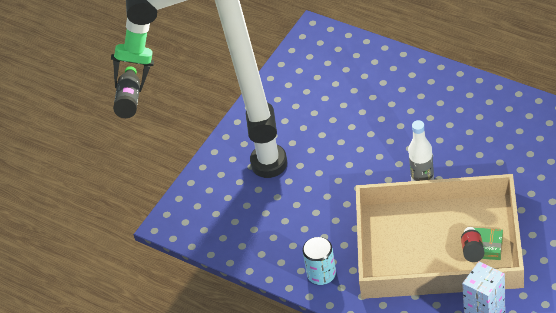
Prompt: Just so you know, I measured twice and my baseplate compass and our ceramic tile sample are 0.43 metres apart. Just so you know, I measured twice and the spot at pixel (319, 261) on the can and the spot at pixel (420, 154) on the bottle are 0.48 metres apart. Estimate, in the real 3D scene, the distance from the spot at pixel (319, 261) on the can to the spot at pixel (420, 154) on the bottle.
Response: 0.48 metres.

